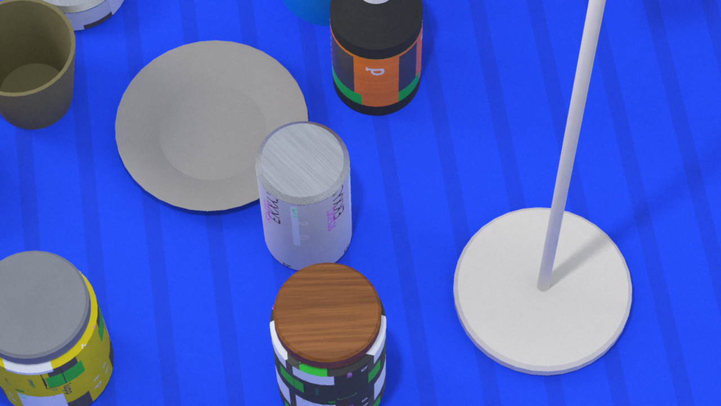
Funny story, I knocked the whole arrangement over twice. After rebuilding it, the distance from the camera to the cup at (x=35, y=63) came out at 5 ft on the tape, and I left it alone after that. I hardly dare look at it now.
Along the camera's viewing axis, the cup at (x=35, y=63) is 5 ft out.
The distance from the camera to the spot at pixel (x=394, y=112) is 4.9 ft.
